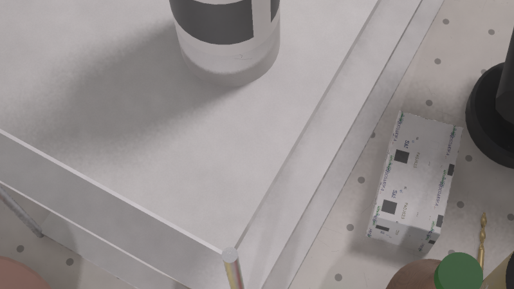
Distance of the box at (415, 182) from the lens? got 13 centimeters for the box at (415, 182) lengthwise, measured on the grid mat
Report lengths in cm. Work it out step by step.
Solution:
True size: about 13.0 cm (as stated)
Edge pixels: (400, 245), (432, 119)
Size in the image = sqrt((432 - 400)^2 + (245 - 119)^2) = 130 px
Focal length: about 830 px
Depth = focal length * true size / size in the image = 830 * 13.0 / 130 = 83.0 cm
